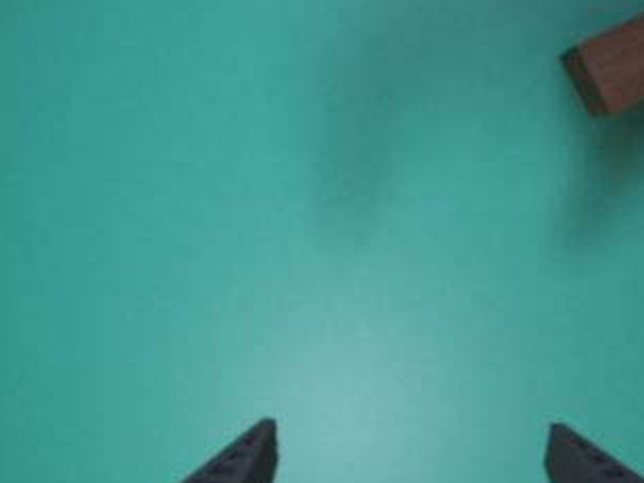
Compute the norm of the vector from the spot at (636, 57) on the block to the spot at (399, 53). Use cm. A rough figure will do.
9 cm
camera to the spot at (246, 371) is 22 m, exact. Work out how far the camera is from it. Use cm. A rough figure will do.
I think there's been a mix-up: it looks like 22 cm, not 22 m.
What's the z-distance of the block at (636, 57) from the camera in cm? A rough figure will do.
16 cm
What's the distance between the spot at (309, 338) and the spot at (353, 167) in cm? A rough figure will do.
7 cm
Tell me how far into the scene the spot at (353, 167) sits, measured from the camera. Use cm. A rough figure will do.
20 cm
